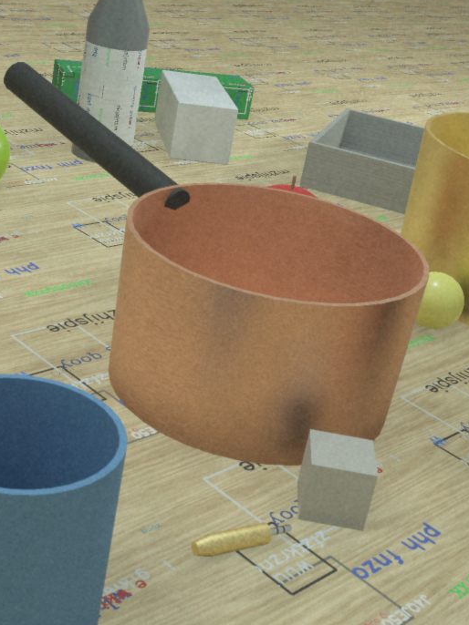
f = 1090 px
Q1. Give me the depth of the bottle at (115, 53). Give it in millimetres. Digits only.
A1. 919

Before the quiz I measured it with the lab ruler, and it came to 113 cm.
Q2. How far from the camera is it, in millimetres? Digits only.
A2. 1130

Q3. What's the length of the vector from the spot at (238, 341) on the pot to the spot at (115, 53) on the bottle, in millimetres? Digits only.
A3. 565

